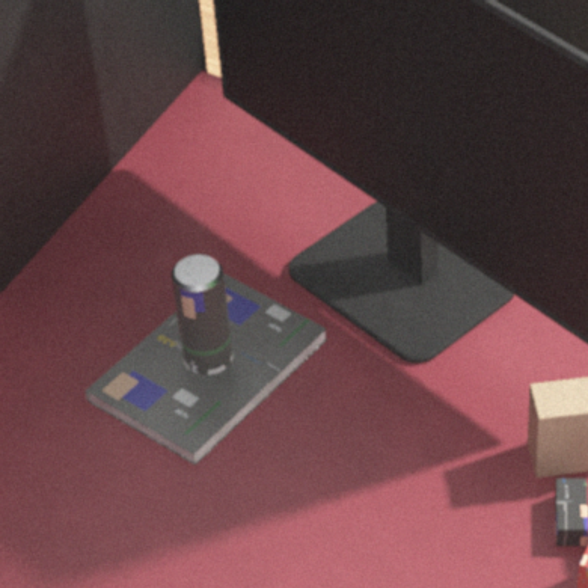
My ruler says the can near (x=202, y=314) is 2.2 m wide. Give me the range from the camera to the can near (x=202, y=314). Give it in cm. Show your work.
2.2 m can't be right, so I'll go by the picture.
Real size: about 5.1 cm
Edges: (178, 318), (227, 312)
Apparent size = sqrt((227 - 178)^2 + (318 - 312)^2) = 49 px
Focal length: about 1970 px
Depth = focal length * real size / apparent size = 1970 * 5.1 / 49 = 205.0 cm
